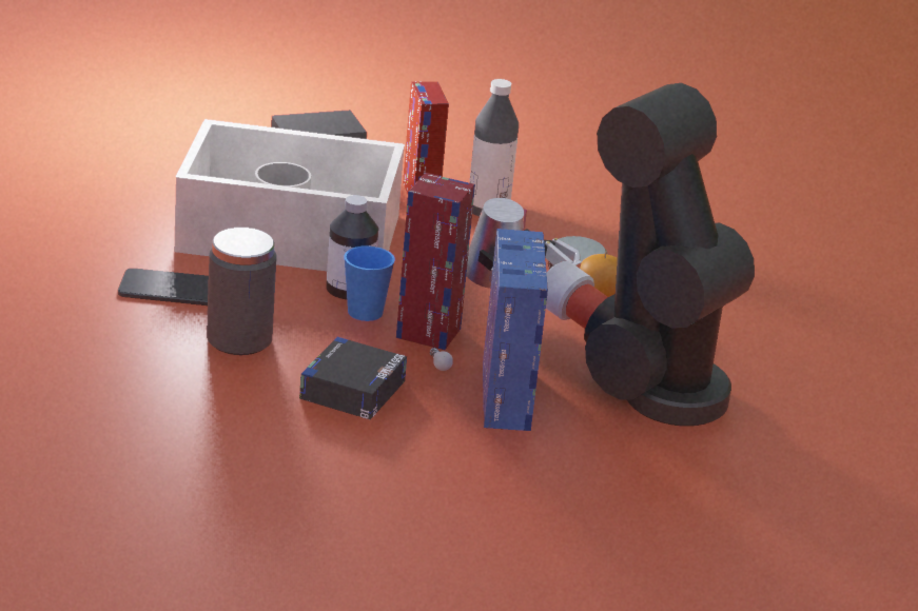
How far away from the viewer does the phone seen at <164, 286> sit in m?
3.09
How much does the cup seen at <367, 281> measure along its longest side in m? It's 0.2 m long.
0.2
